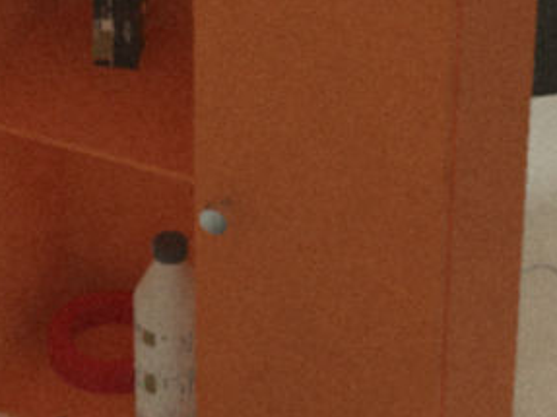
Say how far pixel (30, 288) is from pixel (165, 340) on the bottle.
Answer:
0.19 metres
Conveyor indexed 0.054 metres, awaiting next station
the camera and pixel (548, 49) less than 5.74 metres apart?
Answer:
yes
